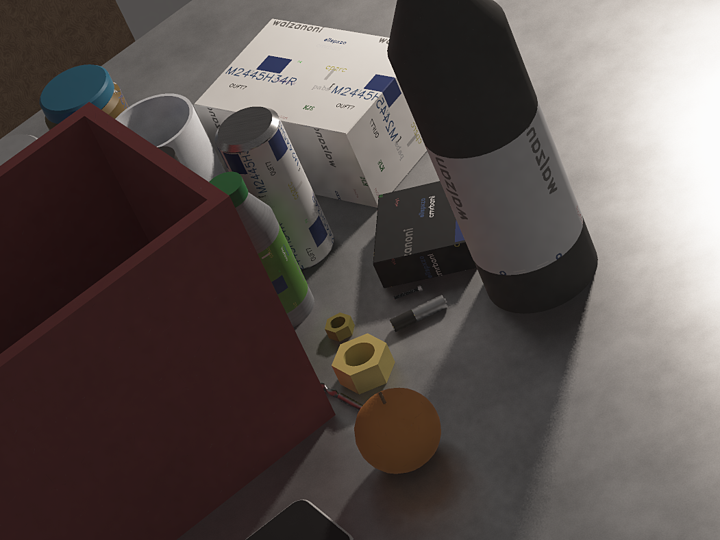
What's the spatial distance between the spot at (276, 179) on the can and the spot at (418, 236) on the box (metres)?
0.12 meters
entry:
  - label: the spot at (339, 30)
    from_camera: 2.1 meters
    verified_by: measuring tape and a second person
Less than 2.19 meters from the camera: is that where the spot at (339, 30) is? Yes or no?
yes
